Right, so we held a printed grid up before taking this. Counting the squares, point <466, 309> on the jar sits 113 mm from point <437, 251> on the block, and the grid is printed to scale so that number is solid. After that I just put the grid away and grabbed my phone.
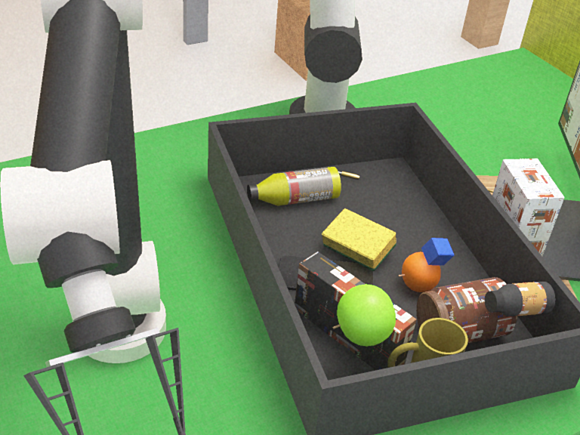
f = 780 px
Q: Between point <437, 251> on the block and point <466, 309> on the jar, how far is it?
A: 113 mm.
